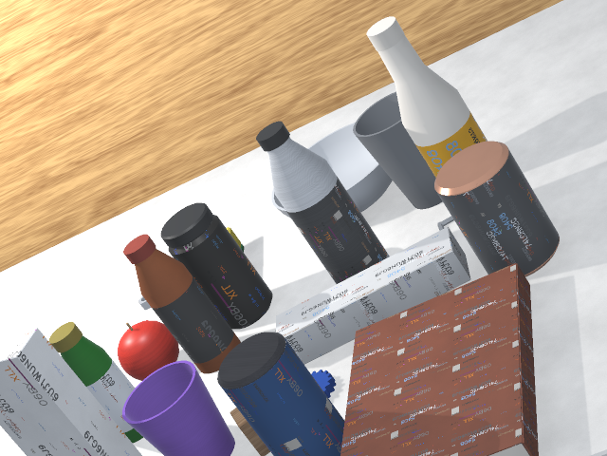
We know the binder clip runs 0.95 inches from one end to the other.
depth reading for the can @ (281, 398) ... 47 inches
